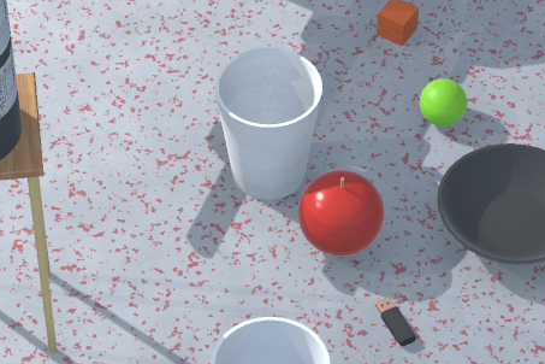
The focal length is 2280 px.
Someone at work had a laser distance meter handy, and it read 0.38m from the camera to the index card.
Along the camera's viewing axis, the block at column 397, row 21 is 2m out.
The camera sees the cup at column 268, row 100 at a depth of 1.9m.
